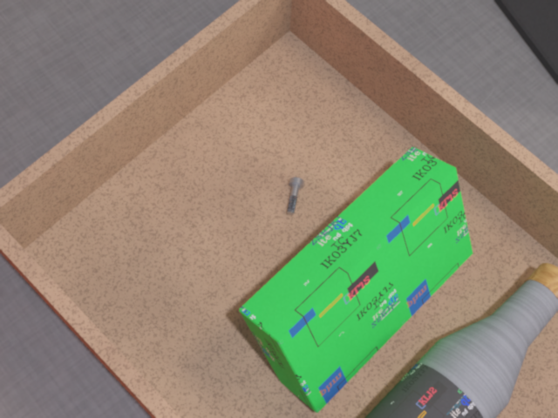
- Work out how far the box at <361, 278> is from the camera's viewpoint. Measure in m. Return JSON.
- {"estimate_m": 0.515}
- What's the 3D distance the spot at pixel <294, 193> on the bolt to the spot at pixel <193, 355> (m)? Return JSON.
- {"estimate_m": 0.14}
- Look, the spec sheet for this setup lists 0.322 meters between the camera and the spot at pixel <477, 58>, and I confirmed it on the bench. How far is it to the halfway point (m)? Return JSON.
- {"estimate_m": 0.161}
